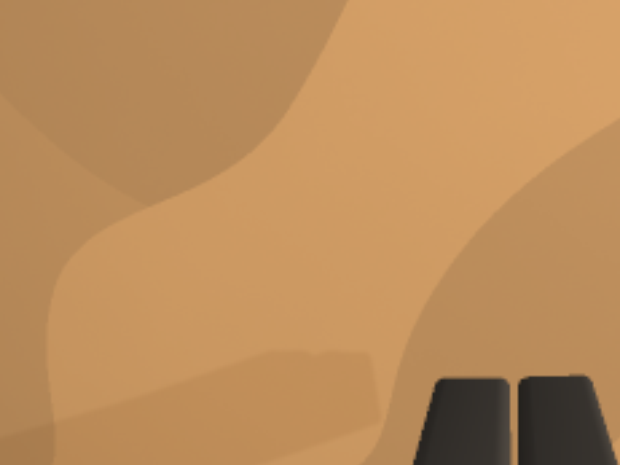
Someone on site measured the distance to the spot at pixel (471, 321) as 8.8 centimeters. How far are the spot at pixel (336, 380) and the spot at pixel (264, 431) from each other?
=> 1.7 centimeters
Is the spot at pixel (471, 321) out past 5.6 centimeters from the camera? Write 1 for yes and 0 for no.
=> 1
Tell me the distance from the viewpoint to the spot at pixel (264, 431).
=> Depth: 10.5 centimeters.
